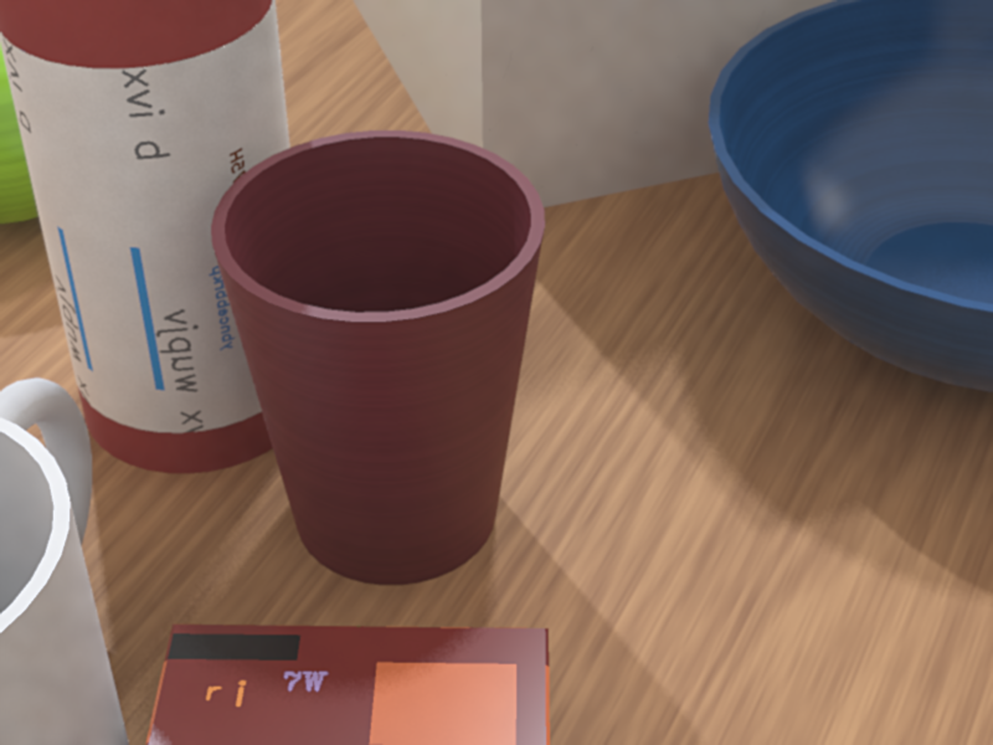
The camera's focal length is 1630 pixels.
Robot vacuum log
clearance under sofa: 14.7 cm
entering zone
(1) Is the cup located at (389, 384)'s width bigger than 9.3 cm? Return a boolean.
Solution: False
